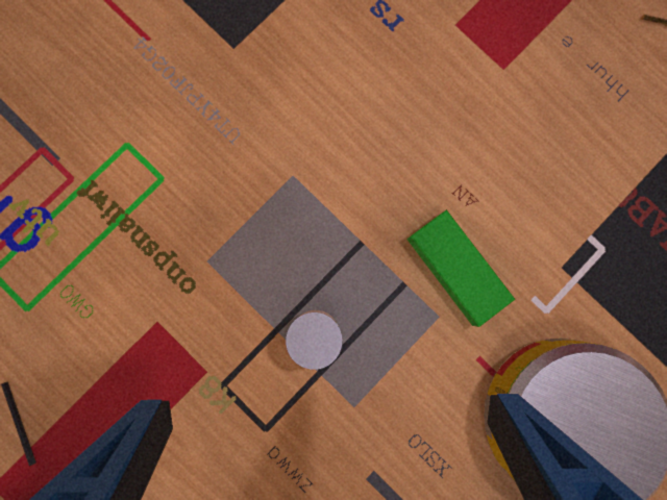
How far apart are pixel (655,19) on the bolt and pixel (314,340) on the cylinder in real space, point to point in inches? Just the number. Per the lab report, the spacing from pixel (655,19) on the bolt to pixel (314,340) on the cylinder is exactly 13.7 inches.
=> 13.7
